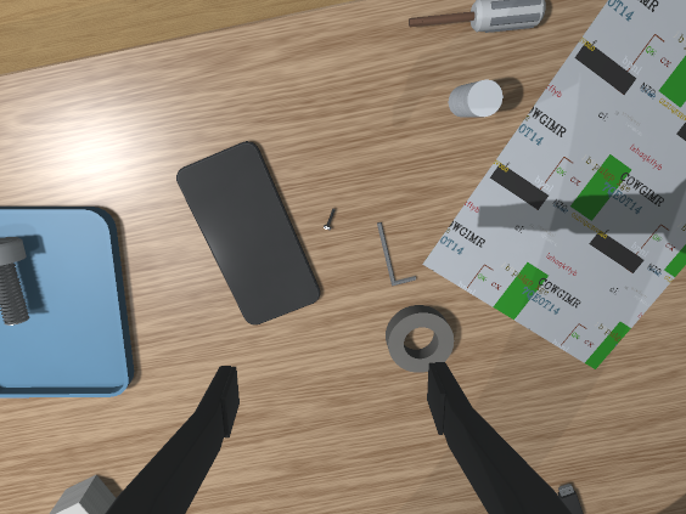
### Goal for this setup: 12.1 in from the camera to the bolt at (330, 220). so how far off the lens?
The camera depth at the bolt at (330, 220) is 16.4 in.

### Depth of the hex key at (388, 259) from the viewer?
The hex key at (388, 259) has a depth from the camera of 17 in.

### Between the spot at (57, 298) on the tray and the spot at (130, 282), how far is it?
Taking depth into account, the spot at (57, 298) on the tray and the spot at (130, 282) are 2.7 in apart.

